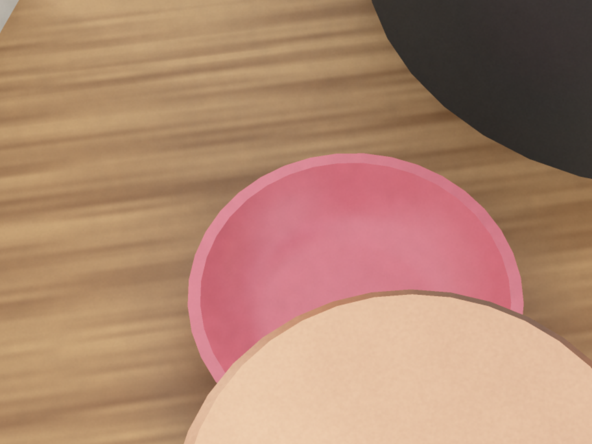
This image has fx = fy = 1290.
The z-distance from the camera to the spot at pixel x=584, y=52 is 0.31 m.
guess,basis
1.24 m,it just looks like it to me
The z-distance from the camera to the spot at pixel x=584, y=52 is 0.31 m.
